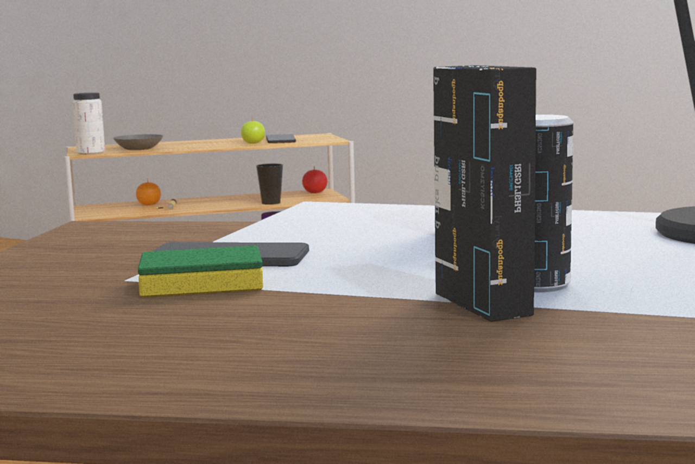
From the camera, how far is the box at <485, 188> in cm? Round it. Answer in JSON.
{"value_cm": 69}
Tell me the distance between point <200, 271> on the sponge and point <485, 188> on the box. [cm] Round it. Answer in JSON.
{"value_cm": 25}
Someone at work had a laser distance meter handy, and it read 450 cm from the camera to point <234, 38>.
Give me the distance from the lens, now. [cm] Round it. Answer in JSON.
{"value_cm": 450}
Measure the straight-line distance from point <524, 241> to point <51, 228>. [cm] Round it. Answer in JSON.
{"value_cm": 495}
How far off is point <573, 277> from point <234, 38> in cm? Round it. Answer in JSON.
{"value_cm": 386}
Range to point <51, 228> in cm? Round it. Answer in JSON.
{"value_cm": 533}
